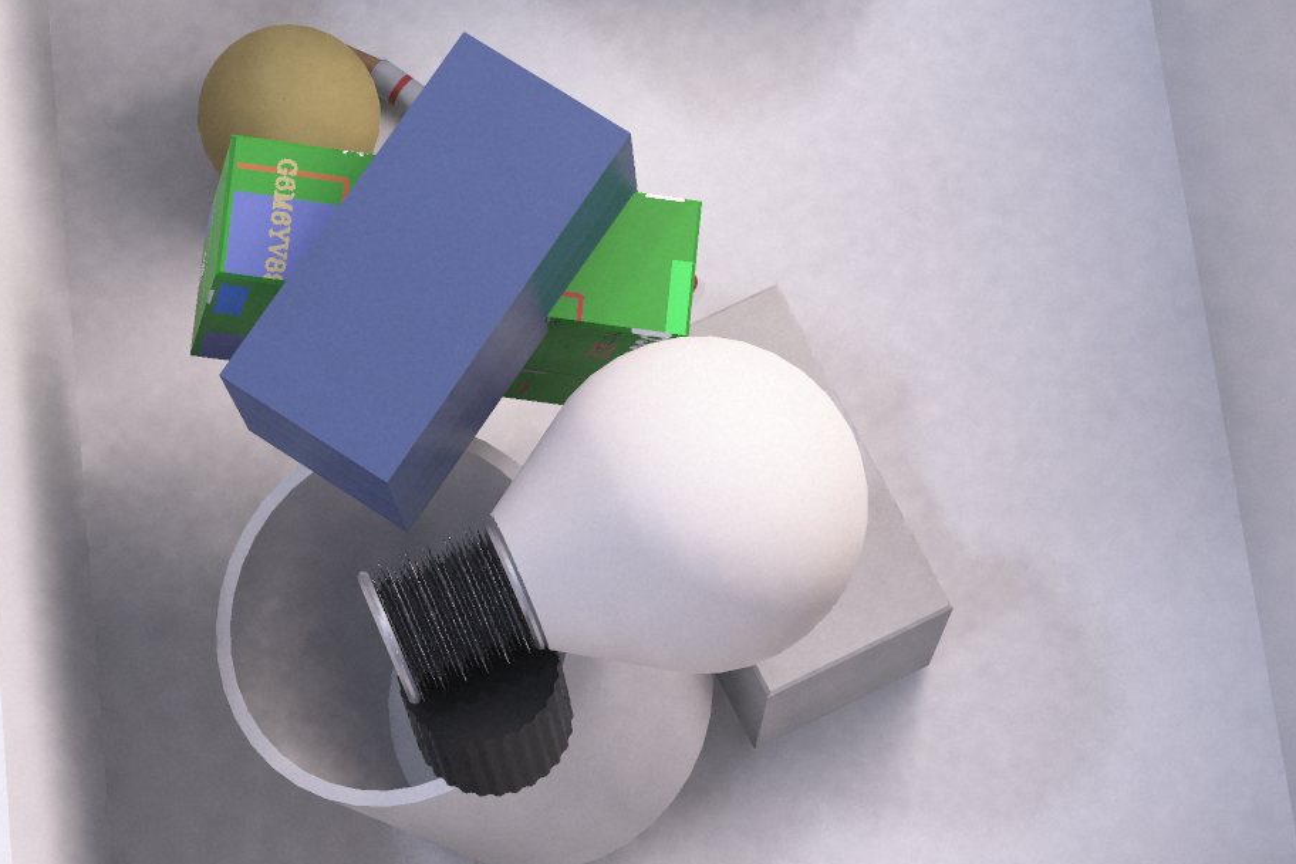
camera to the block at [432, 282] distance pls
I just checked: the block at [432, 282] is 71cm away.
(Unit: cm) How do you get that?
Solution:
Depth = 71.0 cm (given)
There's nothing to calculate: the depth is 71.0 cm.
